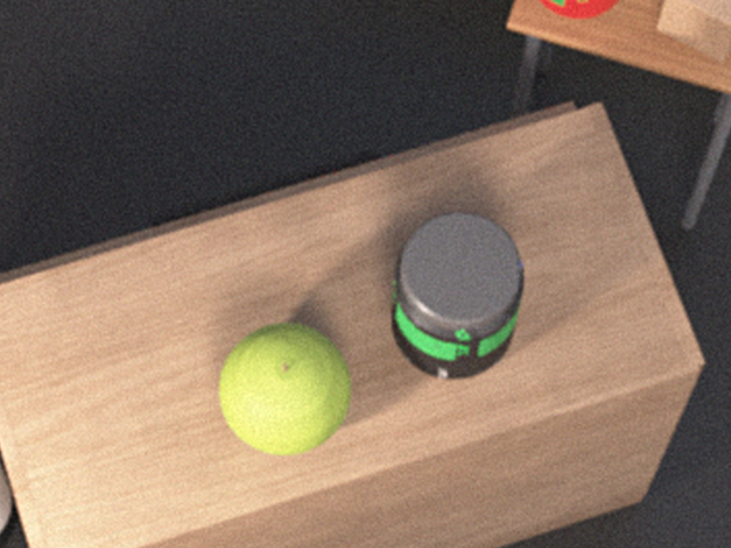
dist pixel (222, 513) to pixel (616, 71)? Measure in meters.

0.63m

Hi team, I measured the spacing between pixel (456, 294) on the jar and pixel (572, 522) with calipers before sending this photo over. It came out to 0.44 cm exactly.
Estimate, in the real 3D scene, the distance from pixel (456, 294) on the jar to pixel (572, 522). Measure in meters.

That 0.44 cm doesn't fit this picture. I'd estimate 0.44m.

